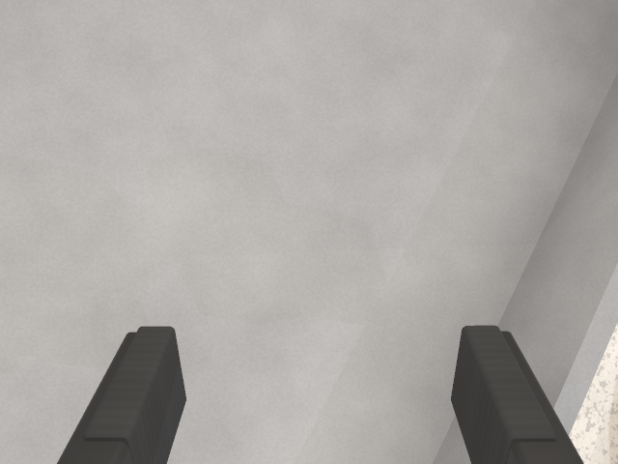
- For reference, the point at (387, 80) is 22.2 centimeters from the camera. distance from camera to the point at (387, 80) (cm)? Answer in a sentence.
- The point at (387, 80) has a depth from the camera of 22.2 centimeters.
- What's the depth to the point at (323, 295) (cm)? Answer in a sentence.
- Along the camera's viewing axis, the point at (323, 295) is 20.8 centimeters out.
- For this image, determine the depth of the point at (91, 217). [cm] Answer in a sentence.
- The range from the camera to the point at (91, 217) is 19.5 centimeters.
